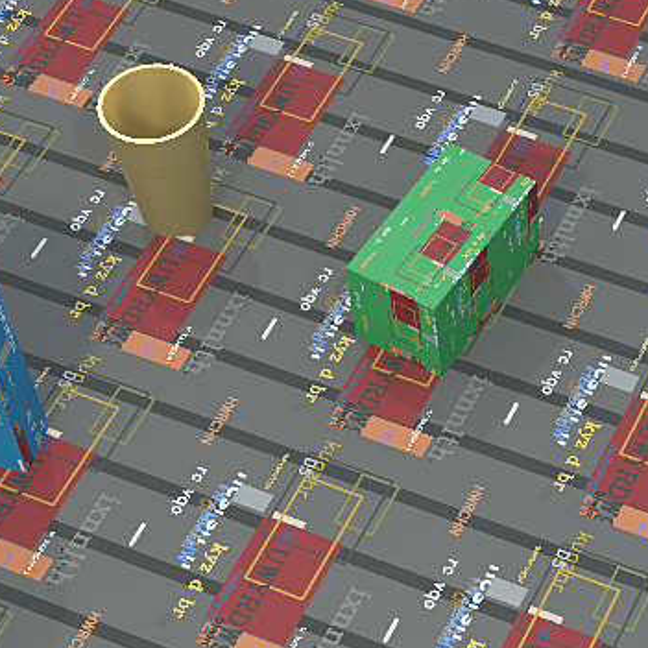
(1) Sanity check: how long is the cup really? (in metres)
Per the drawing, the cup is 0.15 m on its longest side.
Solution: 0.15
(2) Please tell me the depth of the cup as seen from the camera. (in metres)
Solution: 1.94
